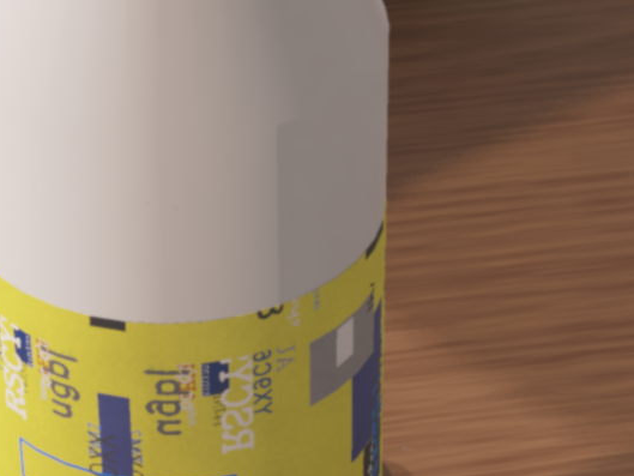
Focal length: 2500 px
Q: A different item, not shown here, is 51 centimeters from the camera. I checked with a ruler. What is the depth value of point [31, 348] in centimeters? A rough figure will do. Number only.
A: 43
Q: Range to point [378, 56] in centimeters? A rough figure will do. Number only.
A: 42
